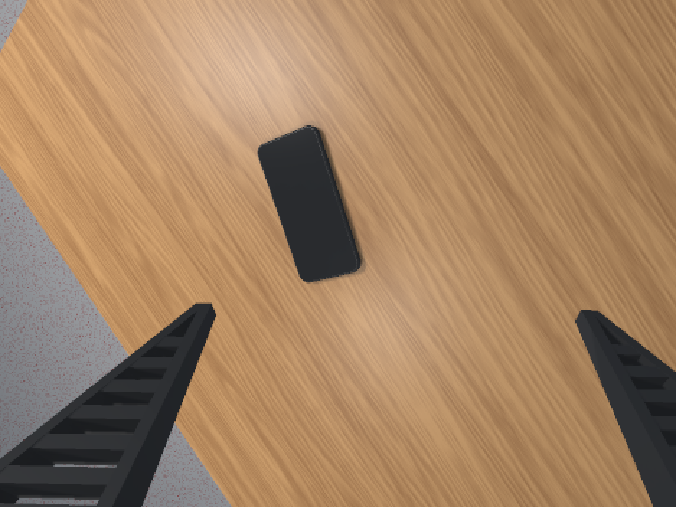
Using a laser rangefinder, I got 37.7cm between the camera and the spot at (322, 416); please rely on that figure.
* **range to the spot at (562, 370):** 26.9cm
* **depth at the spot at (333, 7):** 27.6cm
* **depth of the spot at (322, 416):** 37.7cm
